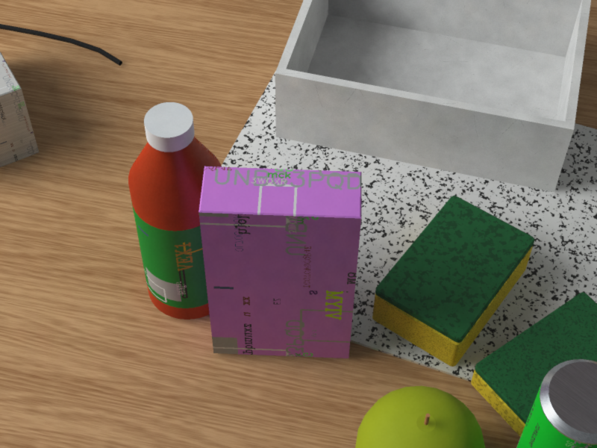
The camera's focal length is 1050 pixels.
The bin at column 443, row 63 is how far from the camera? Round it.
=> About 37 inches
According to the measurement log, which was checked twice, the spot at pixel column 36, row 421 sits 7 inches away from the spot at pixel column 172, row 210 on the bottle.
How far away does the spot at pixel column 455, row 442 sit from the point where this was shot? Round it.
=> About 25 inches
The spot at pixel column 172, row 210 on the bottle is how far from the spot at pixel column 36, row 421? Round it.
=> 7 inches
